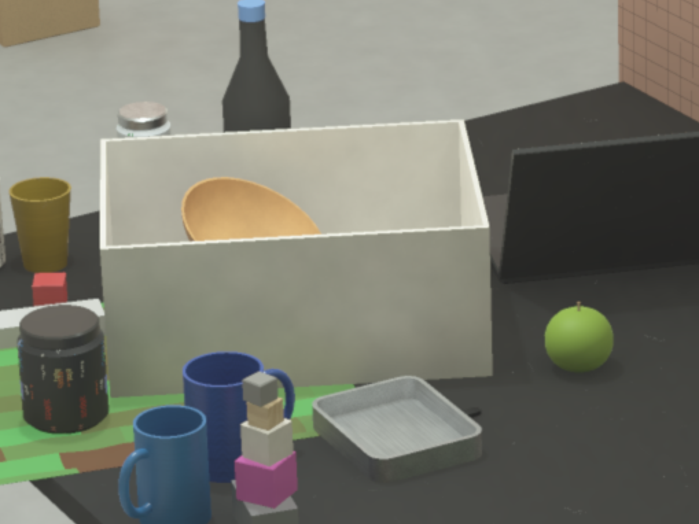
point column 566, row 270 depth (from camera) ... 4 m
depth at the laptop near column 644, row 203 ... 3.94 m
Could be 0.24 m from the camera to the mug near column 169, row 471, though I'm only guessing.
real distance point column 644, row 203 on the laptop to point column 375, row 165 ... 0.3 m
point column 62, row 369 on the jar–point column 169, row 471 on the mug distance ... 0.25 m
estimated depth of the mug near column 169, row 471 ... 3.47 m
